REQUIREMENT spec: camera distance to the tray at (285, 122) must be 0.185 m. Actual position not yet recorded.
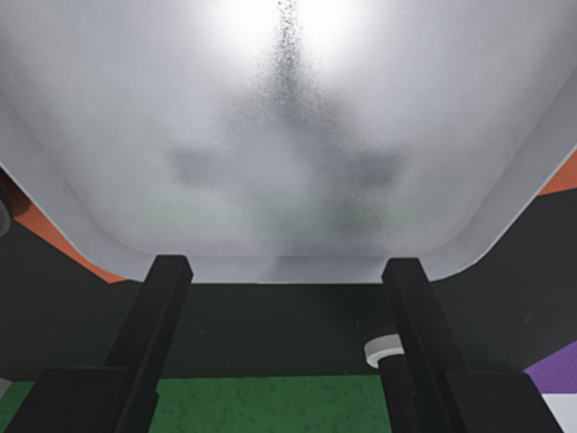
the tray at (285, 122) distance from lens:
0.151 m.
